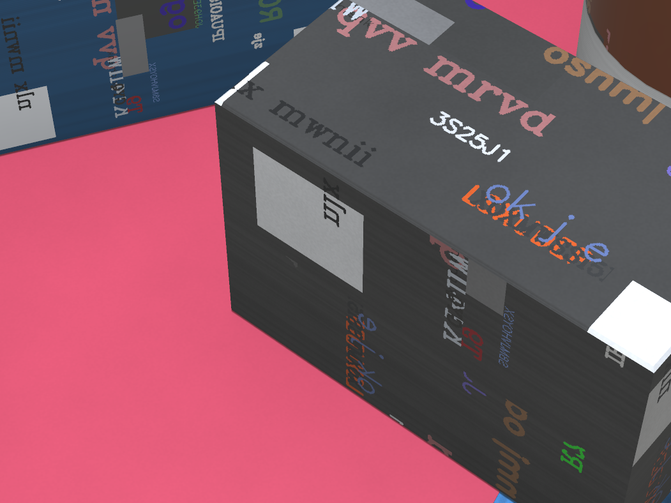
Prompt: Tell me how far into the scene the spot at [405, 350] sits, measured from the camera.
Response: 41.3 centimeters

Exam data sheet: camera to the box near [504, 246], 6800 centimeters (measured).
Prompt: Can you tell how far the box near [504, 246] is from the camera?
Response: About 37.3 centimeters, going by the photo. Is 6800 centimeters a typo?

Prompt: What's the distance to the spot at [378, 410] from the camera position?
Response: 44.1 centimeters

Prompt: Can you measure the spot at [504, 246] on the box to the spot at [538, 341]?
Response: 2.2 centimeters

